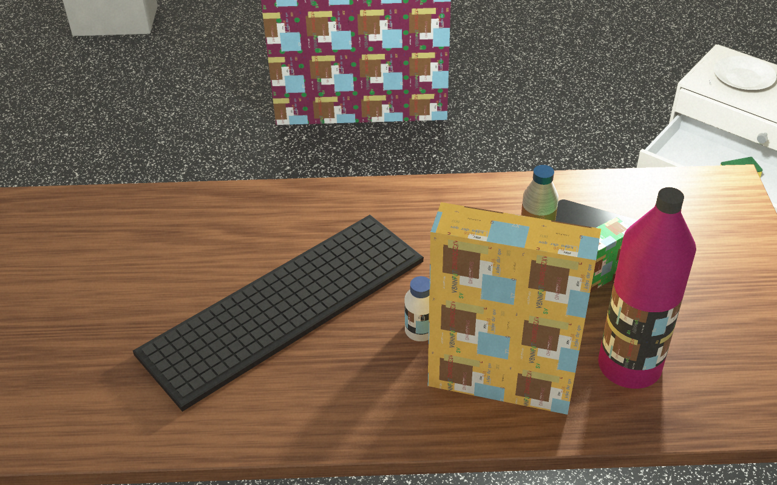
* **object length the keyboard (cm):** 43
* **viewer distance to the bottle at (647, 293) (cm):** 120
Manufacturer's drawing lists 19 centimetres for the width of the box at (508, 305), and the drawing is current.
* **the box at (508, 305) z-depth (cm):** 119
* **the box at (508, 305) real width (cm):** 19
